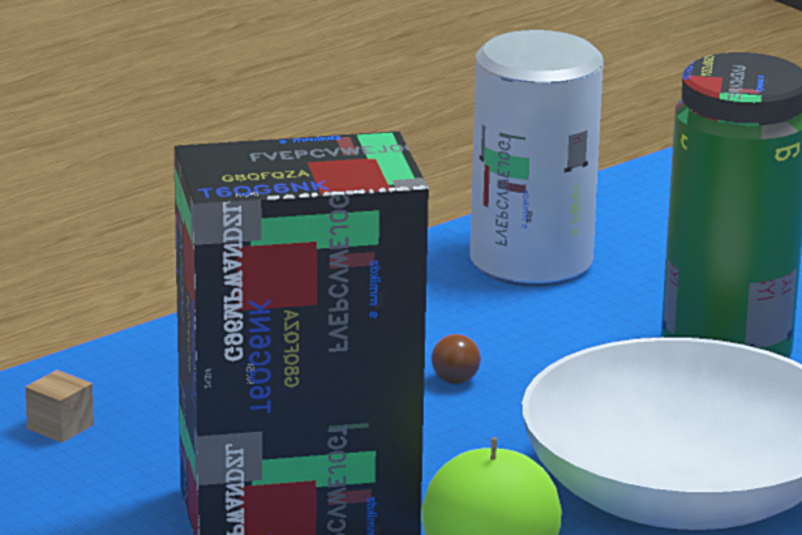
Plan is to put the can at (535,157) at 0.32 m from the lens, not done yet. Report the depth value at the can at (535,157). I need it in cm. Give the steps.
Physical span ≈ 13.4 cm
Endpoints: (532, 286), (540, 30)
Span in pixels = √((540 - 532)² + (286 - 30)²) = 256 px
Focal length ≈ 3180 px
Depth = focal length · physical span / span in pixels = 3180 · 13.4 / 256 = 166.5 cm
